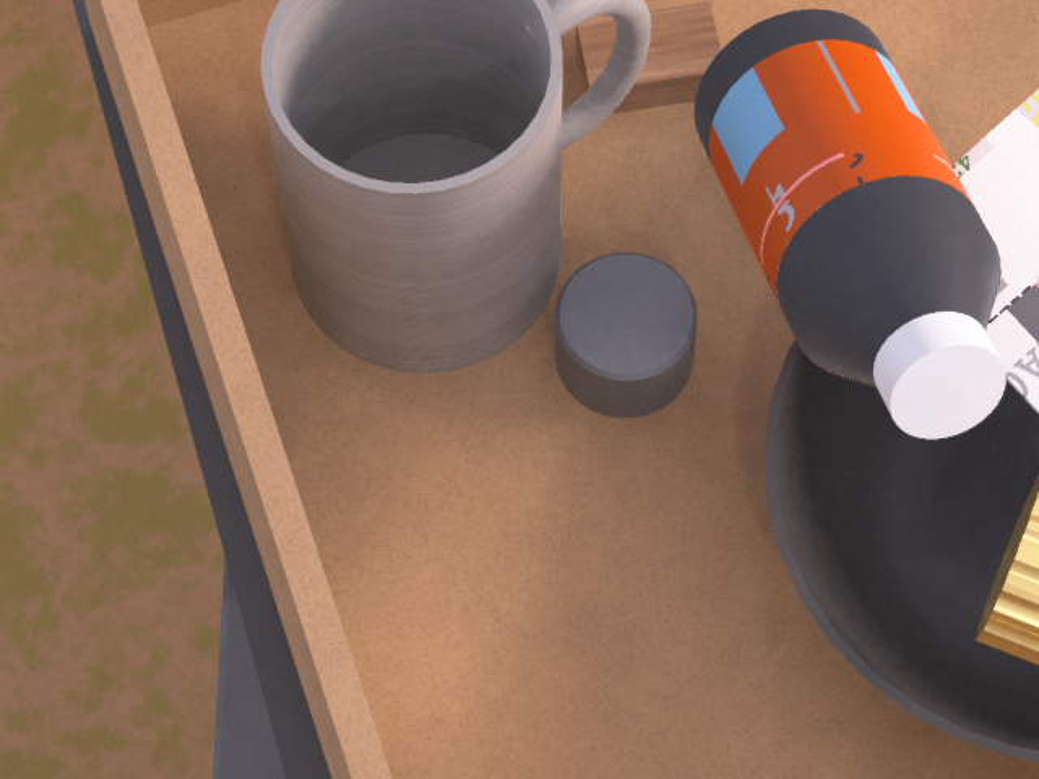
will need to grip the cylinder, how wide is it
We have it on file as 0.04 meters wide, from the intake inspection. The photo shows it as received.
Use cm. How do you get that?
Physical size = 4.0 cm (from the question)
There's nothing to calculate: the width is 4.0 cm.
